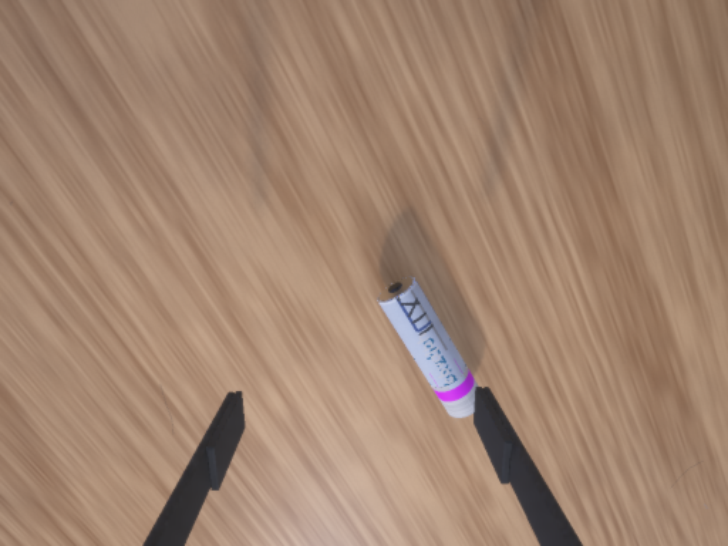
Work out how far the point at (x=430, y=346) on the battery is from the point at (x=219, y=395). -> roughly 10.1cm
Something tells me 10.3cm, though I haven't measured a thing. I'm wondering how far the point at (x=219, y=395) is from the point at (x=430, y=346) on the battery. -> roughly 10.1cm
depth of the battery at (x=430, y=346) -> roughly 17.1cm
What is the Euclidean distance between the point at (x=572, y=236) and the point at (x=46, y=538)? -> roughly 29.5cm
